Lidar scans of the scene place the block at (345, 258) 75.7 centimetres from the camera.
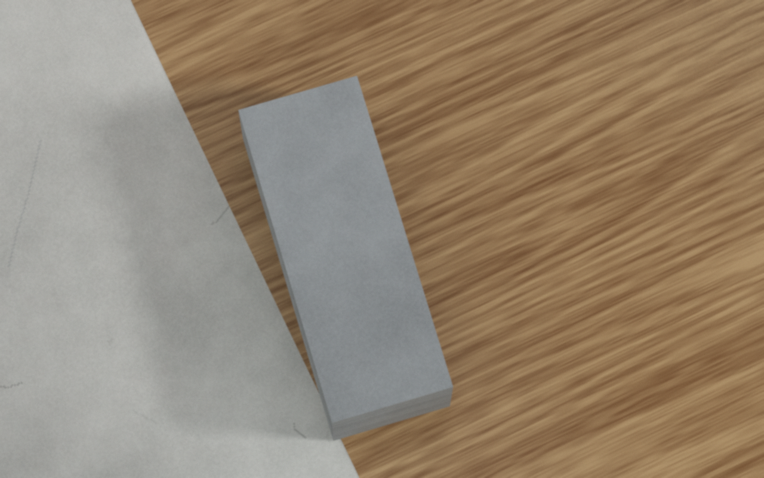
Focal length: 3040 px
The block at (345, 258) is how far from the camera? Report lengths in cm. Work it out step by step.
Depth = 75.7 cm, as given
Answer: 75.7 cm
